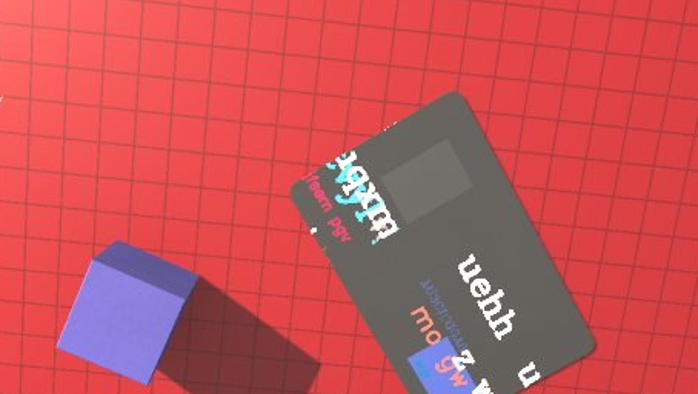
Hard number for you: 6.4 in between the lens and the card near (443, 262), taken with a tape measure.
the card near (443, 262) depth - 6.4 in
